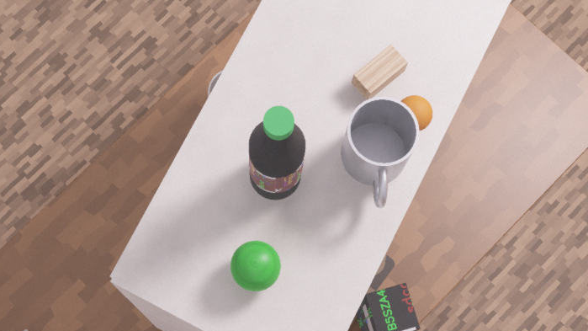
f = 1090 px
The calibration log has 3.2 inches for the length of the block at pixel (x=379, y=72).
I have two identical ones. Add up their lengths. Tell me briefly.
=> That would be 6.4 inches.
